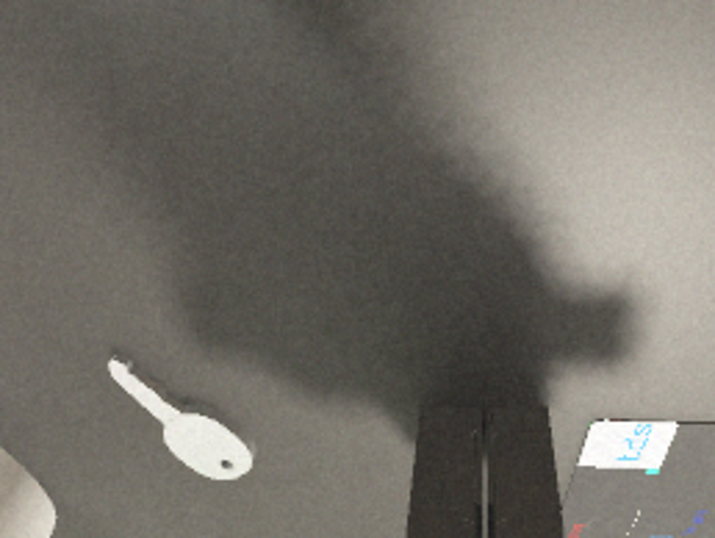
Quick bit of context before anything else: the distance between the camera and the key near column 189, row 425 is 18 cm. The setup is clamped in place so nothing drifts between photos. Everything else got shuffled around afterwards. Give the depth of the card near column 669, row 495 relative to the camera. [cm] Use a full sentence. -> The distance between the lens and the card near column 669, row 495 is 16.6 cm.
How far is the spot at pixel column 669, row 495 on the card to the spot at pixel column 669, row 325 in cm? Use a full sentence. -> Taking depth into account, the spot at pixel column 669, row 495 on the card and the spot at pixel column 669, row 325 are 6.8 cm apart.
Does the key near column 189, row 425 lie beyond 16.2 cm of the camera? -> Yes.
